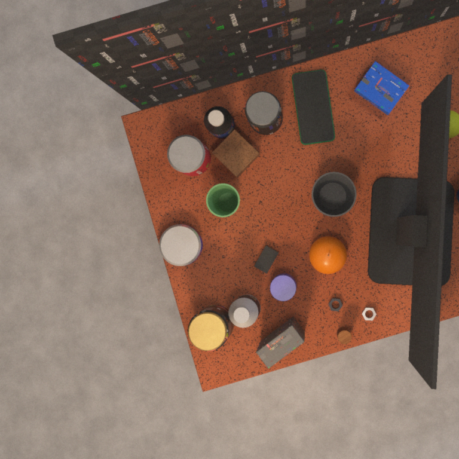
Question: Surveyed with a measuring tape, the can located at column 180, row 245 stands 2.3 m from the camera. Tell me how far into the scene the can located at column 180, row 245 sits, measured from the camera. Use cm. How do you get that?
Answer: Depth = 230.0 cm (your figure)
No estimate is needed, so the answer is 230.0 cm.
